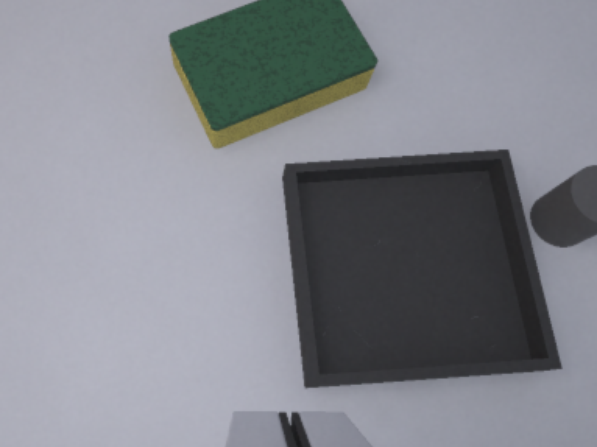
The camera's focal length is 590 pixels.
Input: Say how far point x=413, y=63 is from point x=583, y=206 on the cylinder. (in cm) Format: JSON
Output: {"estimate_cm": 12.6}
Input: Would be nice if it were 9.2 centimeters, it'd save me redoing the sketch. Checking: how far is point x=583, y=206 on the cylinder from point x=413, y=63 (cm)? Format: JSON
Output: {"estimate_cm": 12.6}
